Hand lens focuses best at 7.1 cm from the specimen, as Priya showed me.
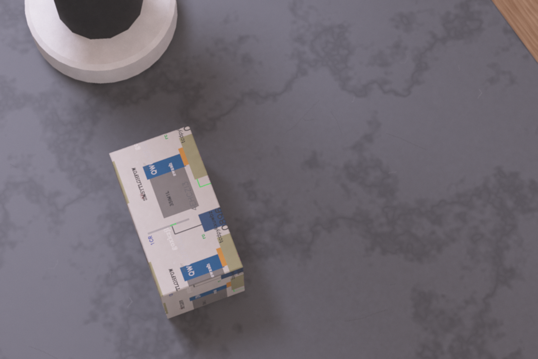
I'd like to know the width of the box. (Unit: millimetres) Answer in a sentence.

The width of the box is 66 millimeters.

